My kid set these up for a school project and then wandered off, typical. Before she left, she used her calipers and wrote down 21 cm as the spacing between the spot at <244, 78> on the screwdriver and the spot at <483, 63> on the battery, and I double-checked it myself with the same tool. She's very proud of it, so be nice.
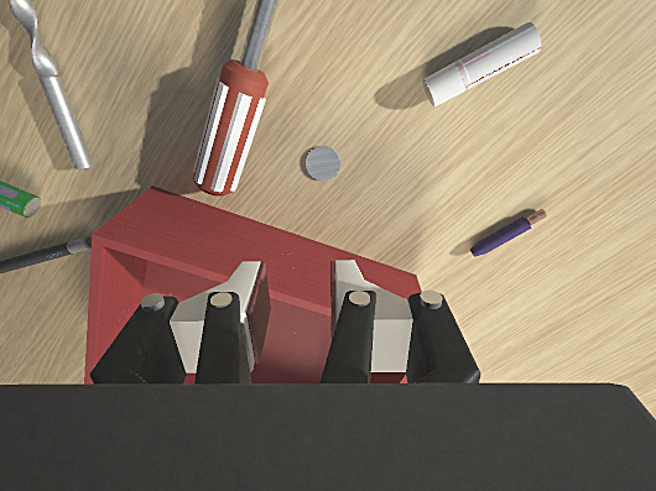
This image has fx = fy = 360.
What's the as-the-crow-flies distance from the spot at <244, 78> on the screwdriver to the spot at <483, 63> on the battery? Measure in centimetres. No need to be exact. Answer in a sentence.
Taking depth into account, the spot at <244, 78> on the screwdriver and the spot at <483, 63> on the battery are 21 cm apart.

